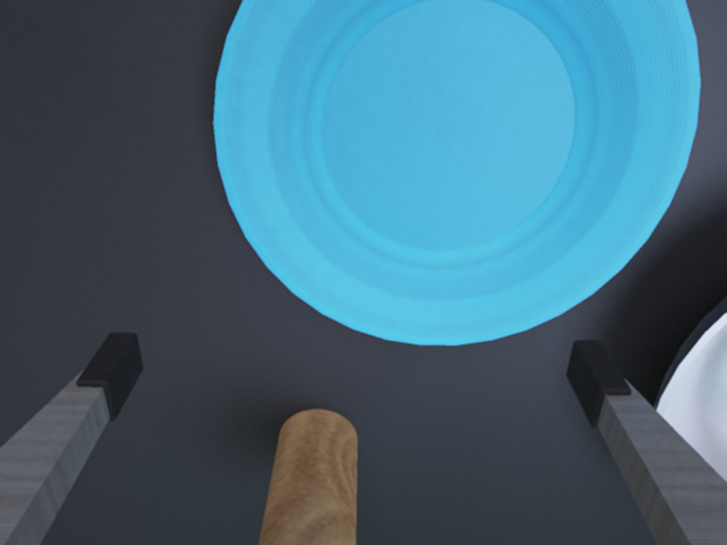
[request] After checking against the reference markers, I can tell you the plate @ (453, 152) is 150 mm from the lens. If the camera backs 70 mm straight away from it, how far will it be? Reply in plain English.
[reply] That would be 220 mm.
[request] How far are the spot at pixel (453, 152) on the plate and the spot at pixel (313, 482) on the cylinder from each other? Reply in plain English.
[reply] The spot at pixel (453, 152) on the plate and the spot at pixel (313, 482) on the cylinder are 99 mm apart.
